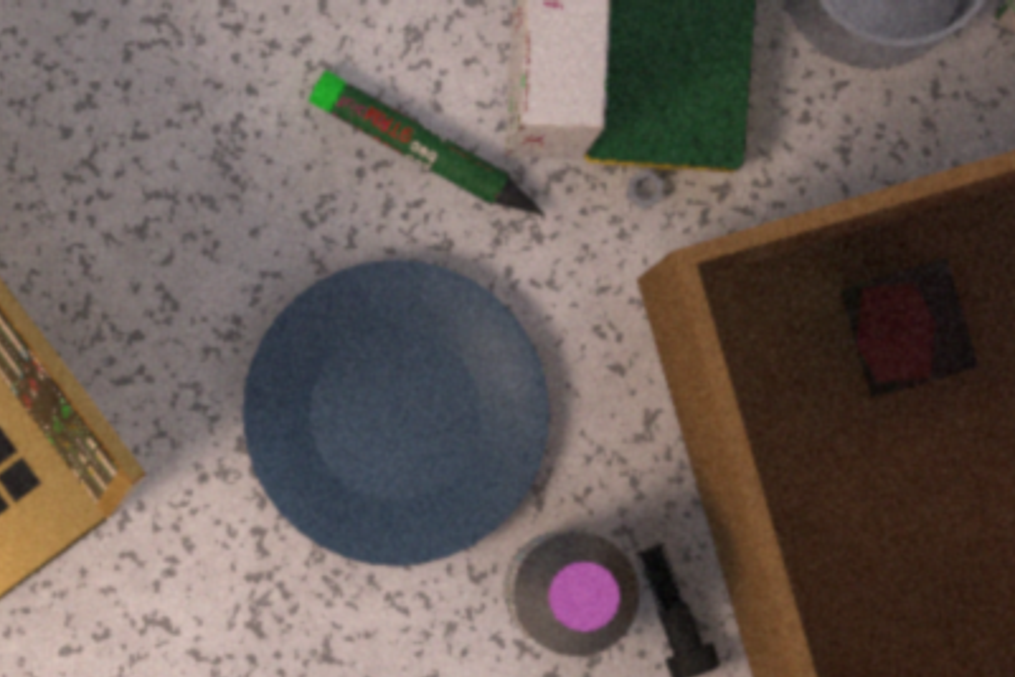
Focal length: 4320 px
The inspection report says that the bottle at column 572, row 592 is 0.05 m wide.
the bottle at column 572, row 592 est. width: 0.05 m.
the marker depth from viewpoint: 1.71 m.
